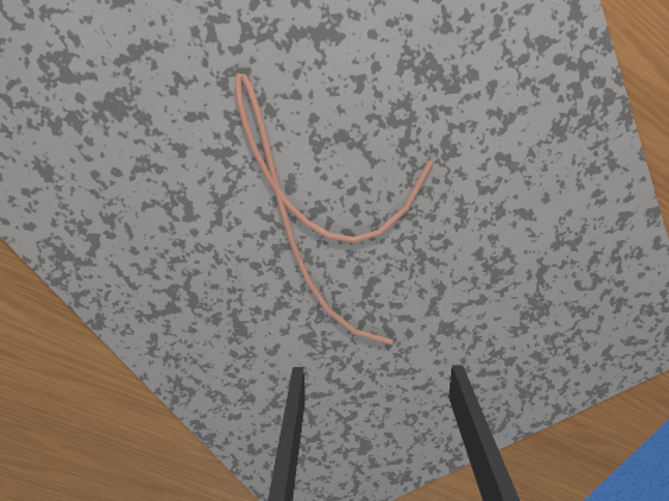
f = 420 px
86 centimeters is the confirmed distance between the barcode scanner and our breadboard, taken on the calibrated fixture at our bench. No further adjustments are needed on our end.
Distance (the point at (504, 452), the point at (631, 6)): 35 centimeters
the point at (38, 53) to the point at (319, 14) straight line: 16 centimeters
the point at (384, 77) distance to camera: 26 centimeters
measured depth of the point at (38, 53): 25 centimeters
